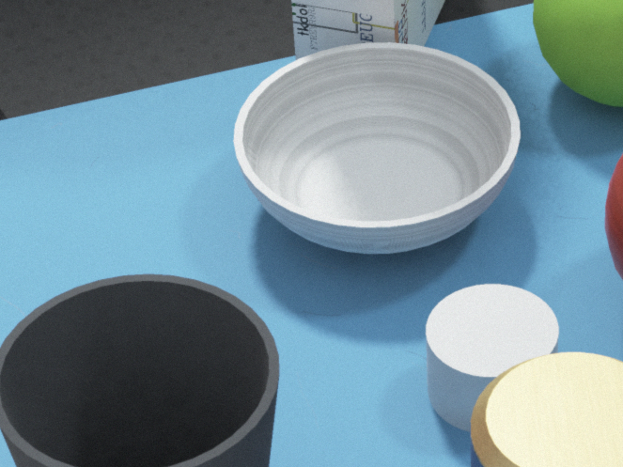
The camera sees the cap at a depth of 80.7 cm.
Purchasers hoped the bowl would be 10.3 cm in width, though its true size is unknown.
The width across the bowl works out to 9.7 cm.
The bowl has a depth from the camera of 91.1 cm.
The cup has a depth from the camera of 76.9 cm.
